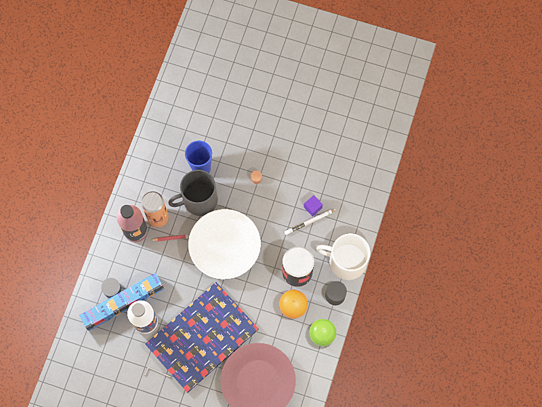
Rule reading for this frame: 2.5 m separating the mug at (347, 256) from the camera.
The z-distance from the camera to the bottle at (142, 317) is 2.3 m.
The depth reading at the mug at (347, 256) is 2.5 m.
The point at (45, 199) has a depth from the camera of 3.2 m.
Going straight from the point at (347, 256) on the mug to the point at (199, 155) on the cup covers 0.4 m.
